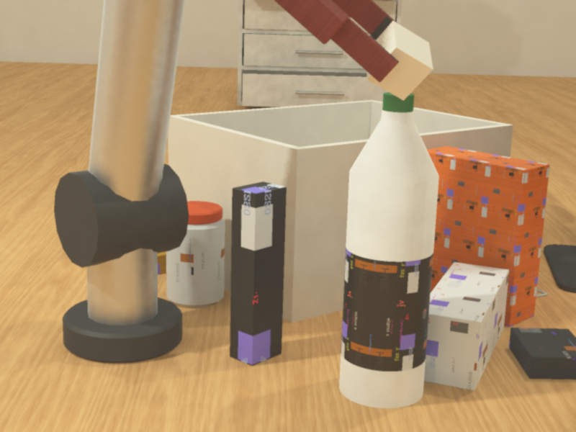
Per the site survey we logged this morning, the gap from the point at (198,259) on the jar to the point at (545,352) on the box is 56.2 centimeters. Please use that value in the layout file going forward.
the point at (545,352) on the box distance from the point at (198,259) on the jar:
56.2 centimeters
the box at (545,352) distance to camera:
128.5 centimeters
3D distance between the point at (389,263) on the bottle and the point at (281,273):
22.1 centimeters
